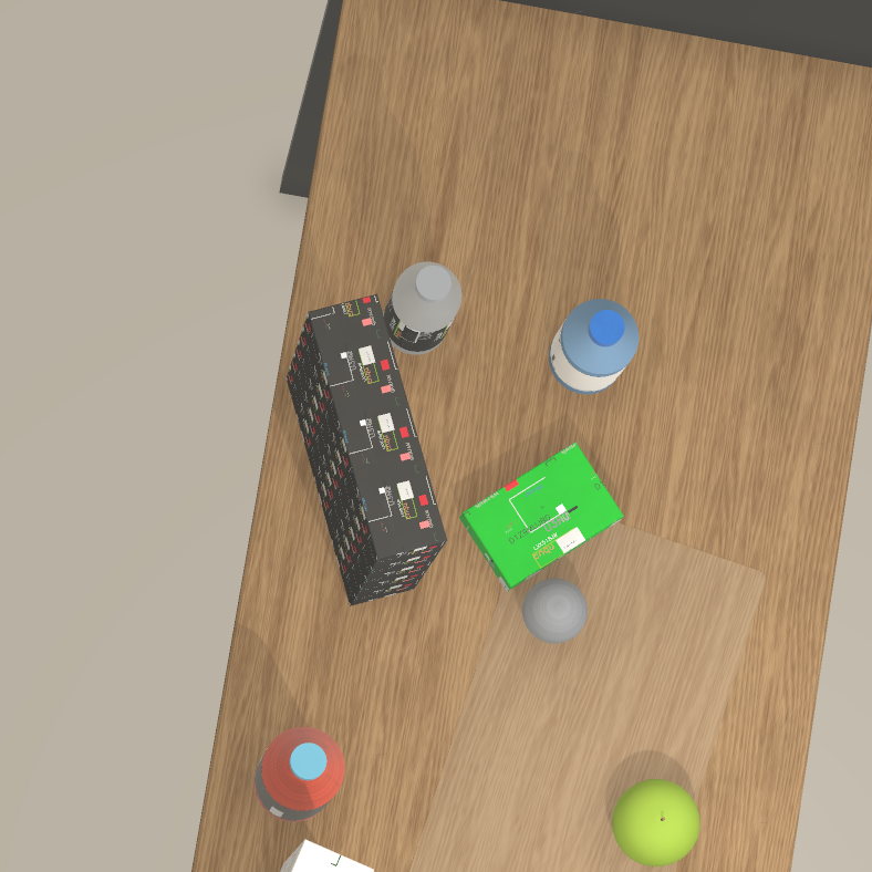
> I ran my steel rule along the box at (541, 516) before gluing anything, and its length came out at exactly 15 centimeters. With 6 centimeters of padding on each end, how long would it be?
27 centimeters
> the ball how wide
7 centimeters
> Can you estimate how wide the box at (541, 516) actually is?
10 centimeters
